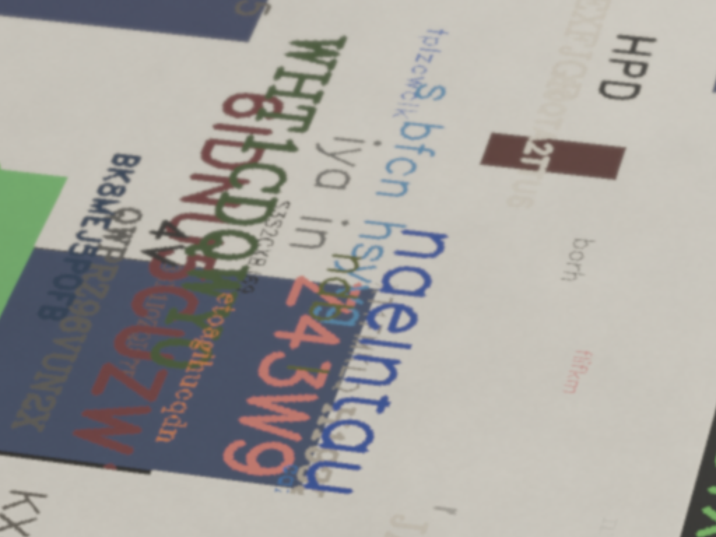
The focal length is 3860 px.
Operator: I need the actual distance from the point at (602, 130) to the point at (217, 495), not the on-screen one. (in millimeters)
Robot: 70 mm
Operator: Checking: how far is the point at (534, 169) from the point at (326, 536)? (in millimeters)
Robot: 60 mm
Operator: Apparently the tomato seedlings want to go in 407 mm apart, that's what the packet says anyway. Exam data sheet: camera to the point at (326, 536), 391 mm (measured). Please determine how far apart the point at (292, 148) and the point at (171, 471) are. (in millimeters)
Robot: 53 mm
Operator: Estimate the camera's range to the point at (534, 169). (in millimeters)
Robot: 432 mm
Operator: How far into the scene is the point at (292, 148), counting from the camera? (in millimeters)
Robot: 438 mm
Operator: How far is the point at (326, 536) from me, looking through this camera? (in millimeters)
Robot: 391 mm
